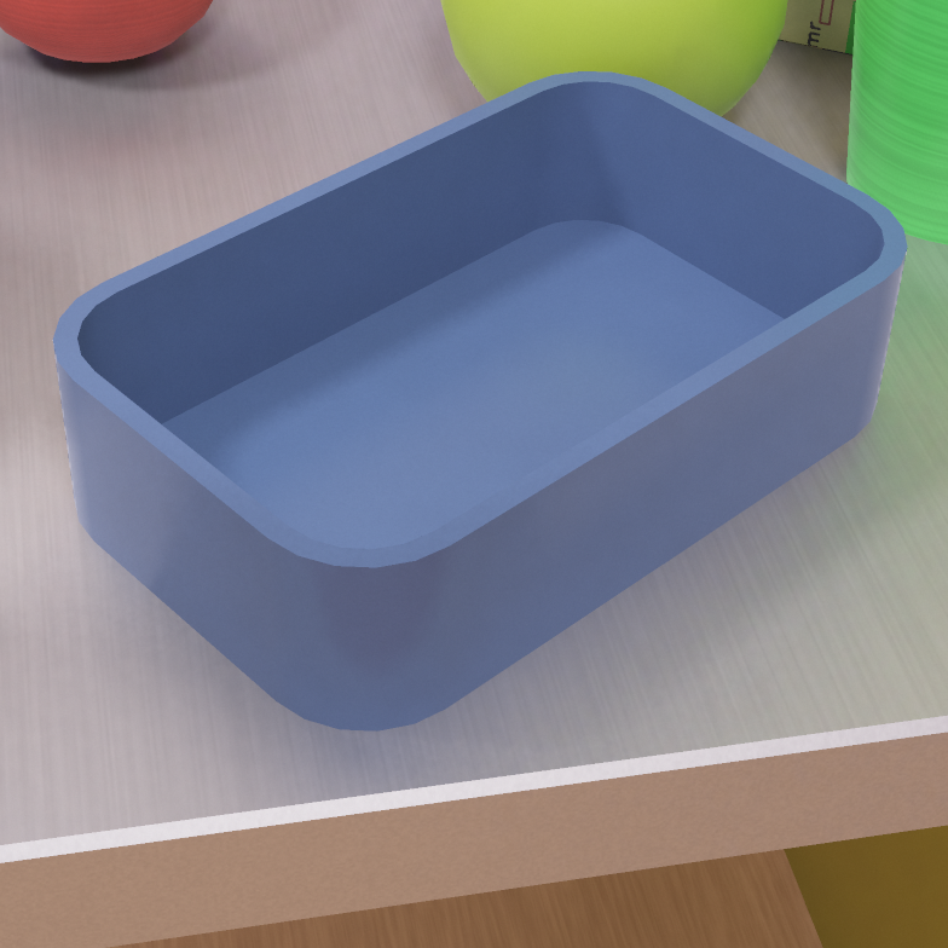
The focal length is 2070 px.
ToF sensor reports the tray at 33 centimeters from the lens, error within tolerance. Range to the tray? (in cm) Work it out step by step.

Depth ~ 33.0 cm (given)
So the depth is 33.0 cm.
